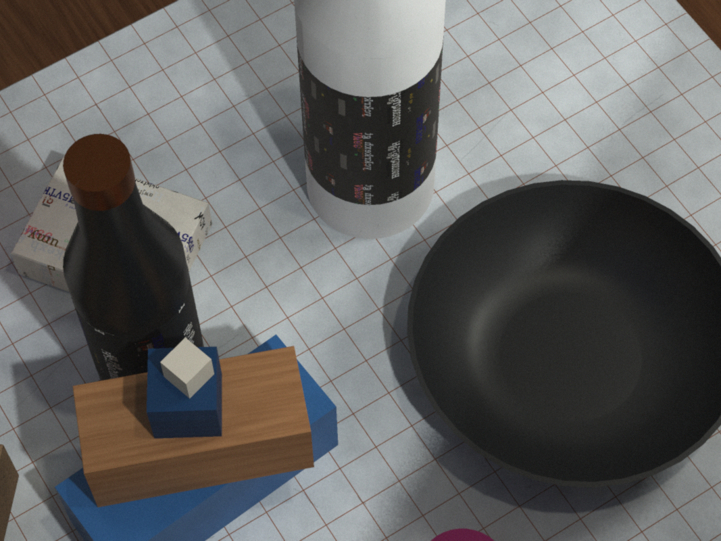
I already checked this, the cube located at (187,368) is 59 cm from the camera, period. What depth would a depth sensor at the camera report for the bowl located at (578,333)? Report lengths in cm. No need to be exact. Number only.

72

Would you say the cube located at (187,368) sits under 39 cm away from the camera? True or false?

false

